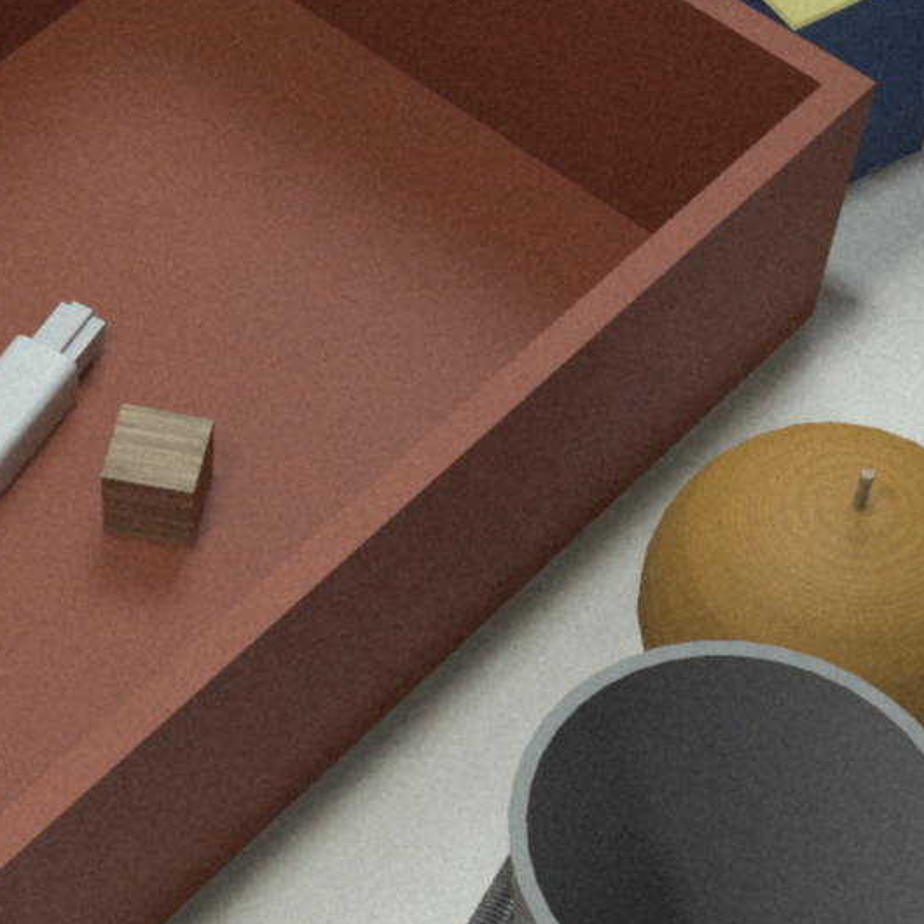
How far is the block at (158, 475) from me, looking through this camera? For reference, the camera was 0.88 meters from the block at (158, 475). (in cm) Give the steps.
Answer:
Distance from the camera ≈ 88.0 cm (your figure)
Answer: 88.0 cm
